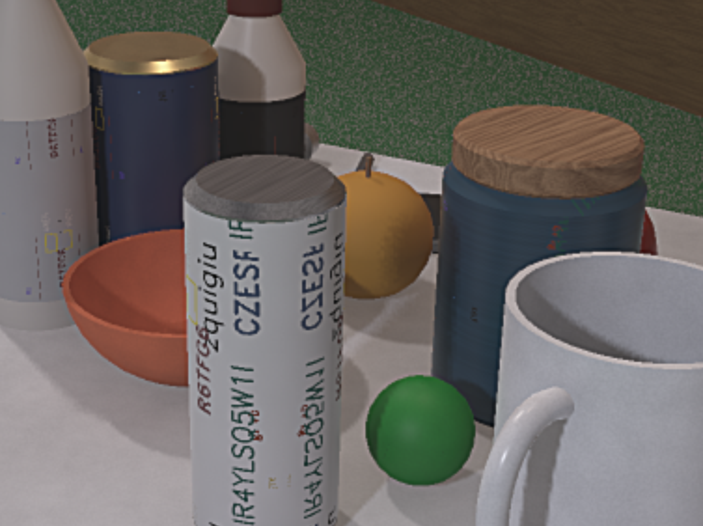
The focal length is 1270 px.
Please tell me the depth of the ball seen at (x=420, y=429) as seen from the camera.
Depth: 46.6 cm.

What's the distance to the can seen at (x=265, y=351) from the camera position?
About 40.7 cm.

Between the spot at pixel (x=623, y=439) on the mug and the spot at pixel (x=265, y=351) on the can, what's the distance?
The distance is about 11.4 cm.

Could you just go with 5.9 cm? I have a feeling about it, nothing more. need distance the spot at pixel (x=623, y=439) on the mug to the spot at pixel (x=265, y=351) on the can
About 11.4 cm.

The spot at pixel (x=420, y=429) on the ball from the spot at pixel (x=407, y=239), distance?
Just about 15.8 cm.

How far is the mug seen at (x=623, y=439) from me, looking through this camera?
It's 38.9 cm away.

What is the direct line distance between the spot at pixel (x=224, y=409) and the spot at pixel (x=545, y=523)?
They're about 11 cm apart.

